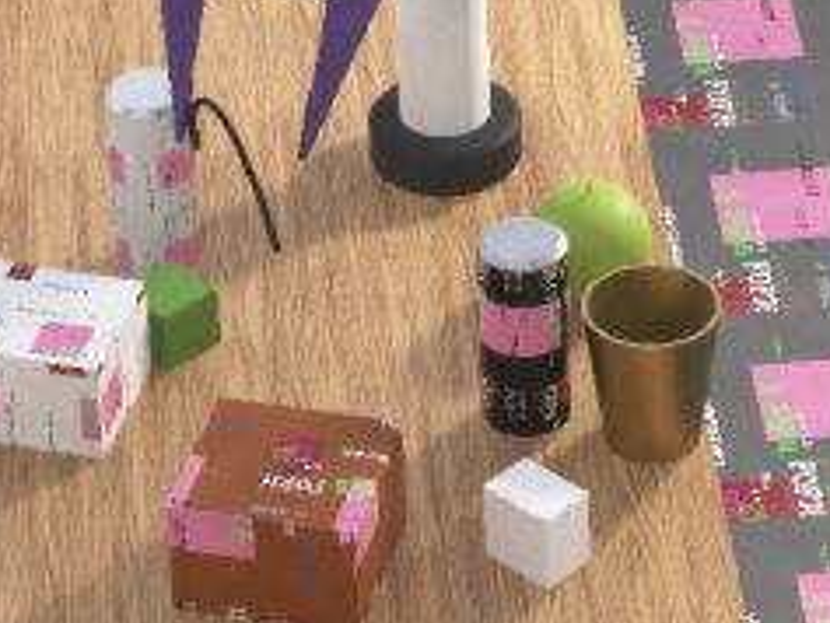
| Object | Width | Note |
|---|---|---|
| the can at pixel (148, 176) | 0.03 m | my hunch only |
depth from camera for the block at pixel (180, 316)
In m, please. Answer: 3.42 m.
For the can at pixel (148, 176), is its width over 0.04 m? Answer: Yep.
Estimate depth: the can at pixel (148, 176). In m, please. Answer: 3.46 m.
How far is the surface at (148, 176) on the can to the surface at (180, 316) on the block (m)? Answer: 0.09 m.
